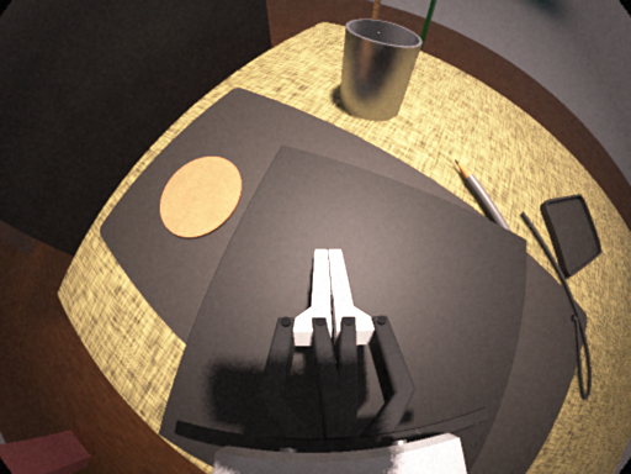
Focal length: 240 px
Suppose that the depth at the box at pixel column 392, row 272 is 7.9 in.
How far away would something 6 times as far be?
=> 47.4 in
